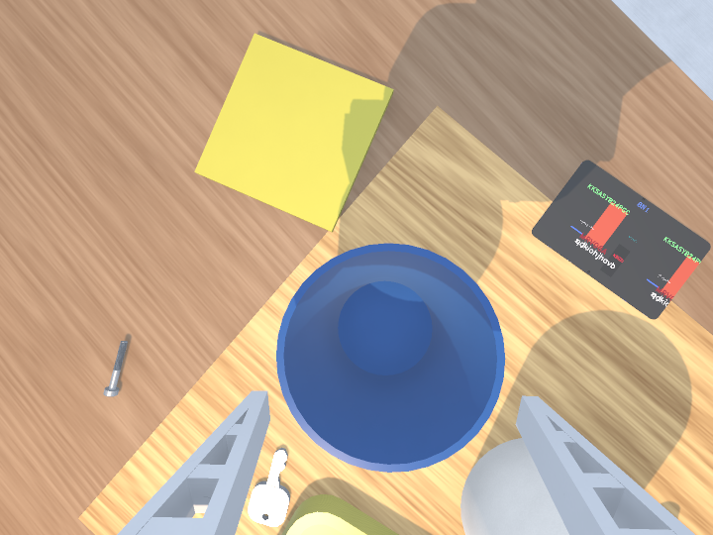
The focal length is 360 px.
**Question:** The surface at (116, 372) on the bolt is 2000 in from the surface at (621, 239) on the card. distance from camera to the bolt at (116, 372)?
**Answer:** 8.7 in.

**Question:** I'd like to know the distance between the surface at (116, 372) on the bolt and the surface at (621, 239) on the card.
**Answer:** It looks closer to 12.2 in, so I'd double-check that 2000 in.

